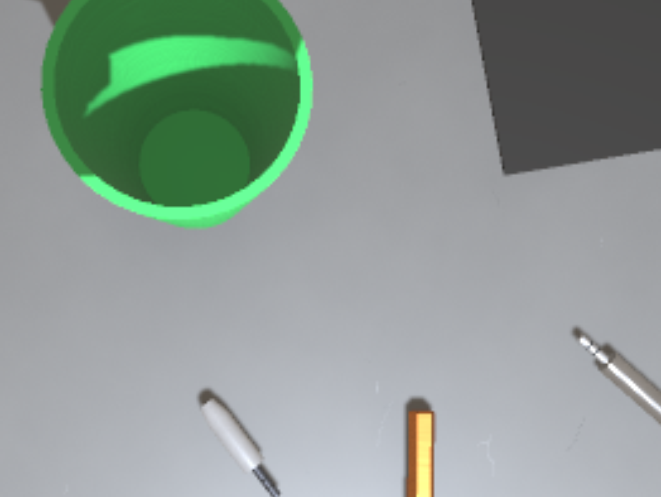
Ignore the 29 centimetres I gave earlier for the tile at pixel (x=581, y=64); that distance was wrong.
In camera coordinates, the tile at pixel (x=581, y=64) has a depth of 33 centimetres.
